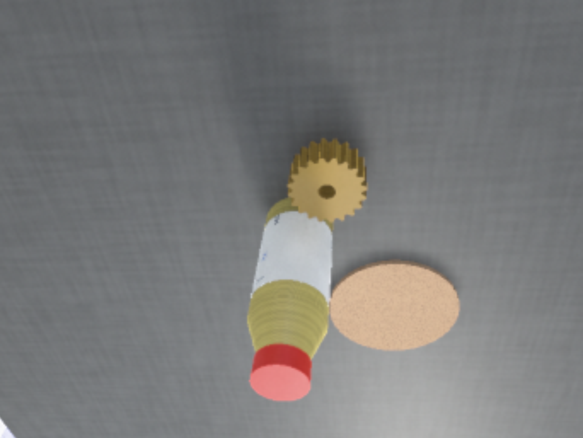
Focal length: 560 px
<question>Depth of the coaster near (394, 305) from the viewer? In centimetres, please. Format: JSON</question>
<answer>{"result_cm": 40.6}</answer>
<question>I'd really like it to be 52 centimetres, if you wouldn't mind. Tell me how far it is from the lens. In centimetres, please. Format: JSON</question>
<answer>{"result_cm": 40.6}</answer>
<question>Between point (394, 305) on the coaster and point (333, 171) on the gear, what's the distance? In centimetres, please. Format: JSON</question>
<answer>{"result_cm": 13.7}</answer>
